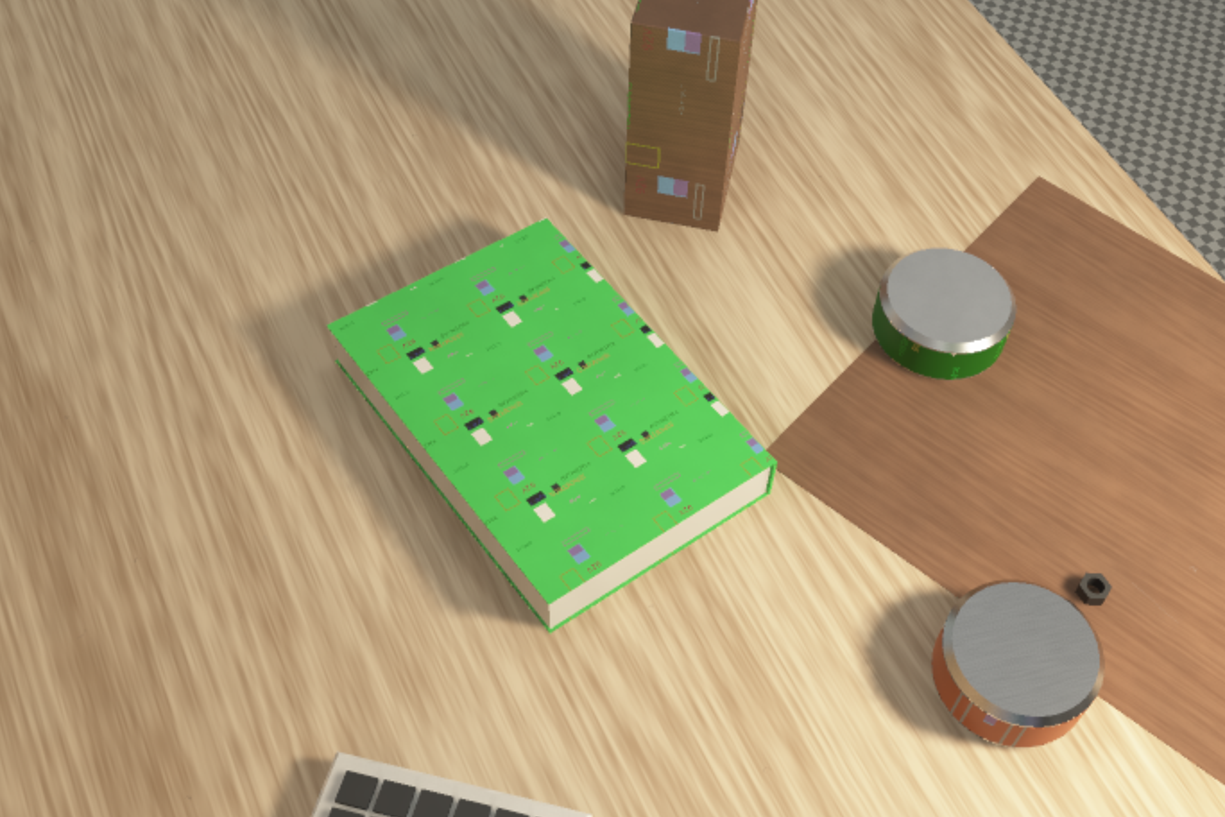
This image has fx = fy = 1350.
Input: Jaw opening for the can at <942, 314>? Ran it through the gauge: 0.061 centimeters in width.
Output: Roughly 8.1 centimeters. The 0.061 centimeters figure must have the wrong number or unit.
